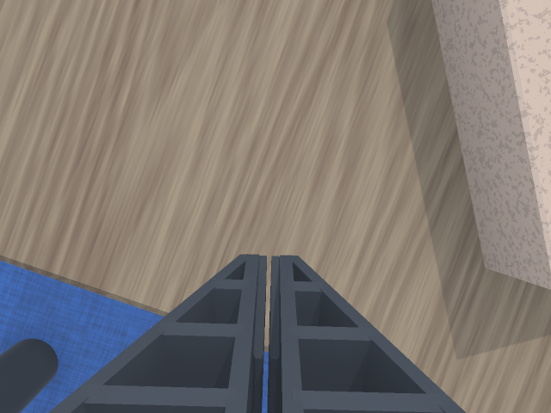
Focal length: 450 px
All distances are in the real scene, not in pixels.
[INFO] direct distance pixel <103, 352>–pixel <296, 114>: 806 millimetres
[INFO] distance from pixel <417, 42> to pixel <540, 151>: 45 millimetres
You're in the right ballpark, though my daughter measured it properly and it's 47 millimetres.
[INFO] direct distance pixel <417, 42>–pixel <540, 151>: 47 millimetres
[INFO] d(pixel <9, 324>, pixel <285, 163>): 884 millimetres
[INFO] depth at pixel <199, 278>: 124 millimetres
